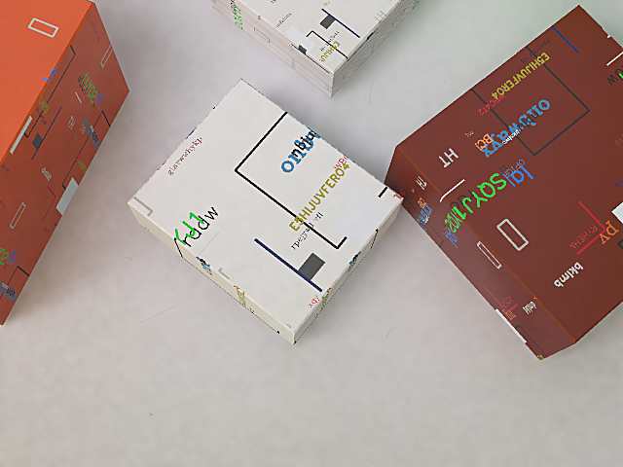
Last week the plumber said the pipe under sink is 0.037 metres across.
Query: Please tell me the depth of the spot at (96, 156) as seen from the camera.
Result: about 0.381 metres
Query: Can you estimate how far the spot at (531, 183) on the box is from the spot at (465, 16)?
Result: about 0.114 metres
